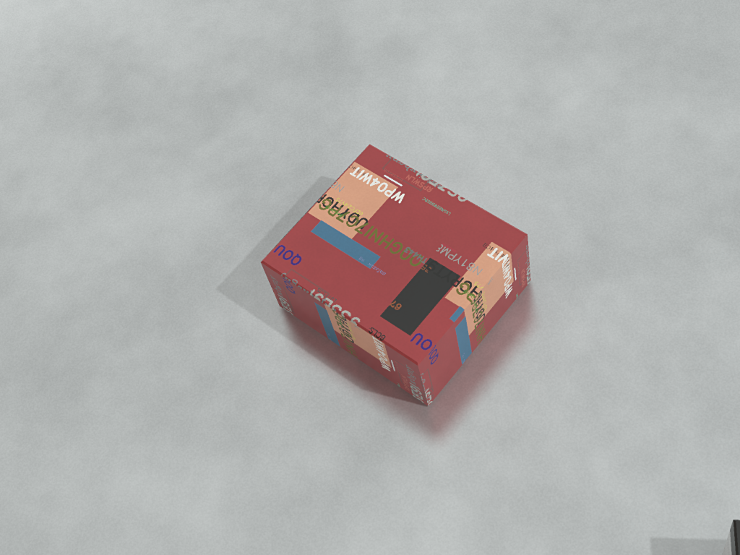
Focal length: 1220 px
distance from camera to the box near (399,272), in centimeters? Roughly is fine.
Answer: 48 centimetres, roughly.
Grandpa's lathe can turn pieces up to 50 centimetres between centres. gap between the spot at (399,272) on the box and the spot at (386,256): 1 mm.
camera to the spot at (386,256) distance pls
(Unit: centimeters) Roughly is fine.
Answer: It's 48 centimetres away.
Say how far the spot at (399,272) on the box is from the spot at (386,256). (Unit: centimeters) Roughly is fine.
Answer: Roughly 1 centimetre. The 1 mm figure must have the wrong number or unit.
